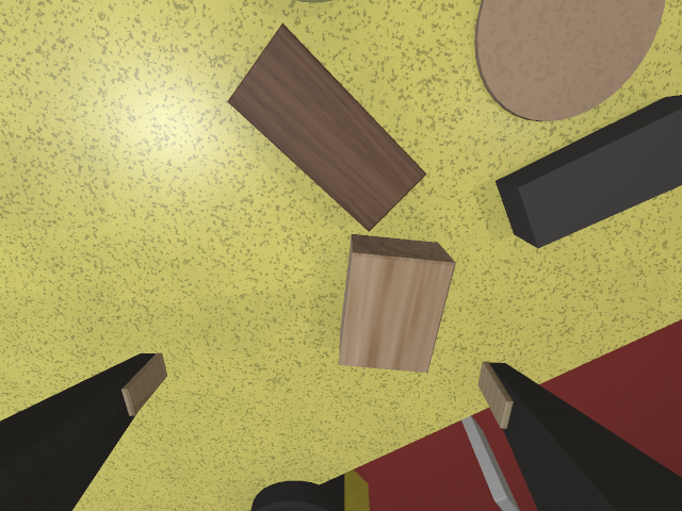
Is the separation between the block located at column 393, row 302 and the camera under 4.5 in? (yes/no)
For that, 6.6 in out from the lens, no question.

No

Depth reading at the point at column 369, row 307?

6.6 in

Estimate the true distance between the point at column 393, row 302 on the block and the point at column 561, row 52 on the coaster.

6 in

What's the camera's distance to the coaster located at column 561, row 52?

6 in

